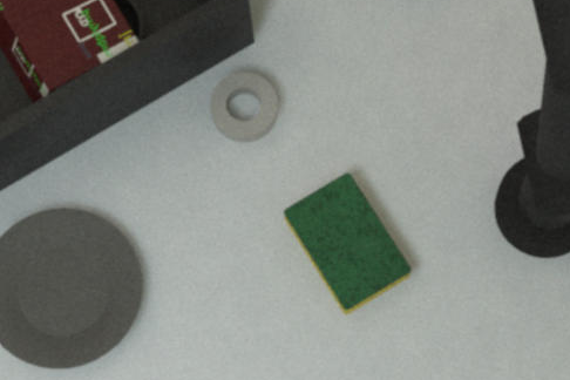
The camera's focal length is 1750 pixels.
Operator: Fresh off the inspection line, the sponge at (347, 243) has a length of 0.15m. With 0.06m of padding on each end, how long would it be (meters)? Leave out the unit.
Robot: 0.27
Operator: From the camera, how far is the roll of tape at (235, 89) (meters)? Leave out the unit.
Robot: 2.21
